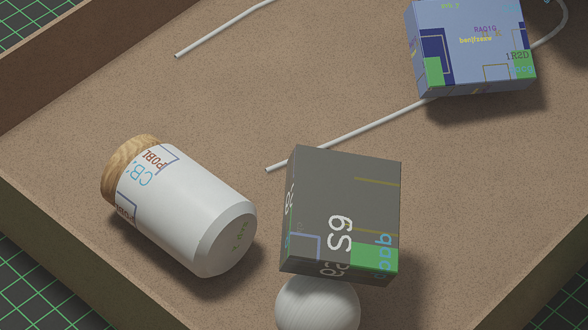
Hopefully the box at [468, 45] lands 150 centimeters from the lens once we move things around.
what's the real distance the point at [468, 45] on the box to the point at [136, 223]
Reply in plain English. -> Somewhere around 28.9 centimeters.
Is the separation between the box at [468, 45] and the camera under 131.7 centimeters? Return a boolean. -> true
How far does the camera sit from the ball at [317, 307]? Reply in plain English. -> Somewhere near 82.2 centimeters.
